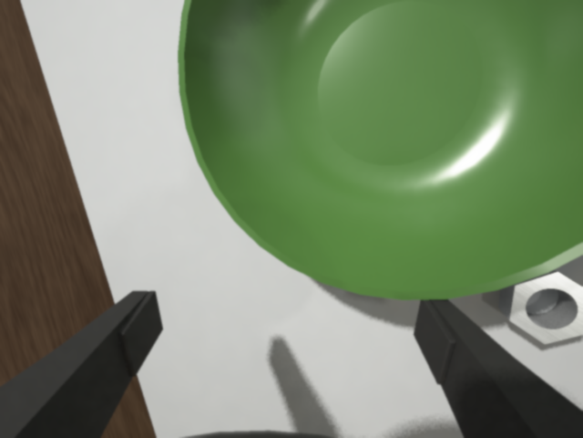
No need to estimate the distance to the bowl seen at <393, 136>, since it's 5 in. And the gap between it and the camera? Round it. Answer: 5 in
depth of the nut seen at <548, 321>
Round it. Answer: 5 in
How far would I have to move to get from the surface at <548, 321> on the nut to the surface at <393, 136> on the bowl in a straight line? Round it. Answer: 4 in
